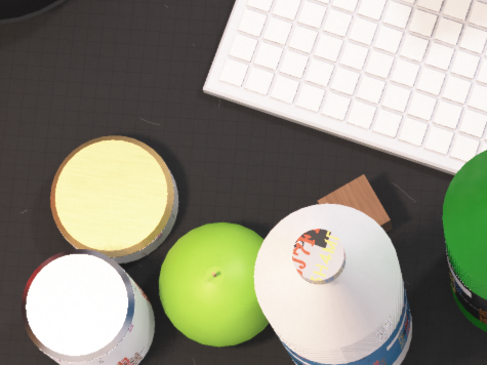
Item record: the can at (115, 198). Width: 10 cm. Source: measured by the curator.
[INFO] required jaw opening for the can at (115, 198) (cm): 10
